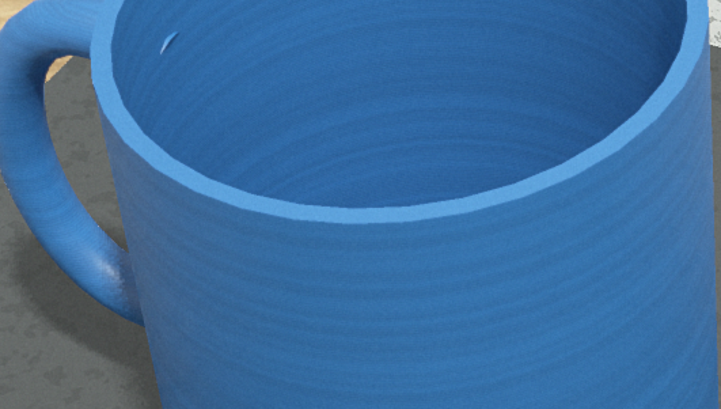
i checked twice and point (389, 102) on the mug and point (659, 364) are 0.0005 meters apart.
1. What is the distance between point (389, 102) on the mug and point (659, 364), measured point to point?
Roughly 0.08 meters. The 0.0005 meters figure must have the wrong number or unit.
